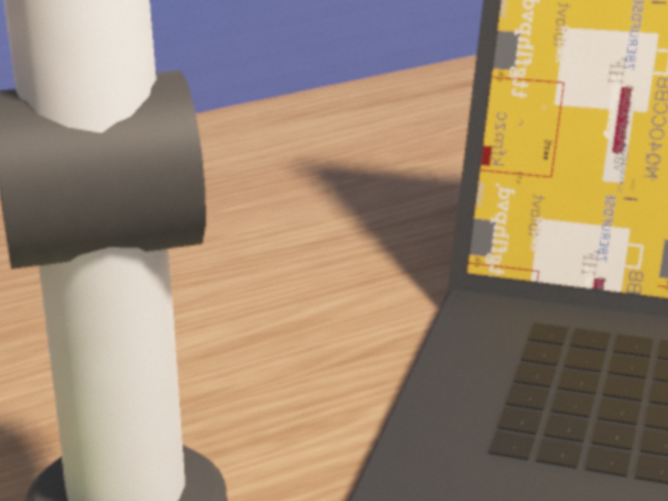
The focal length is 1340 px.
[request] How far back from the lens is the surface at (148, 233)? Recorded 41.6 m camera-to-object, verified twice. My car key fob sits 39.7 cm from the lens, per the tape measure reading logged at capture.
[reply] Roughly 41.6 cm. The 41.6 m figure must have the wrong number or unit.
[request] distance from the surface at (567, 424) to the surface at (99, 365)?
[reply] roughly 21.7 cm
